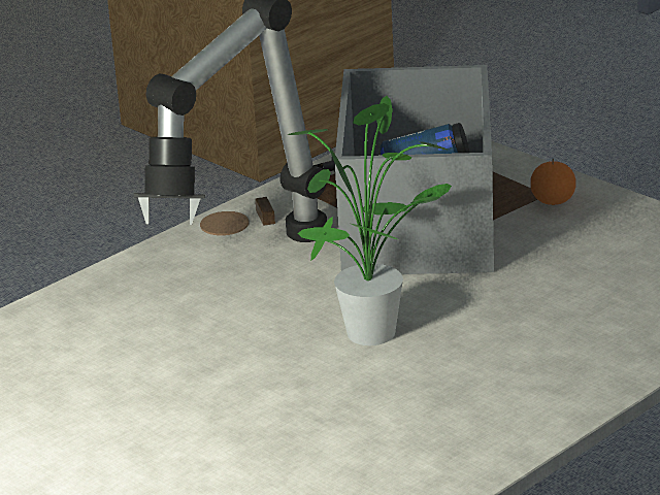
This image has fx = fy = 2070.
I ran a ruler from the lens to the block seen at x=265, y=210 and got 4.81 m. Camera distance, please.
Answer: 4.81 m.
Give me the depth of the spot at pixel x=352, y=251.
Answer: 4.55 m.
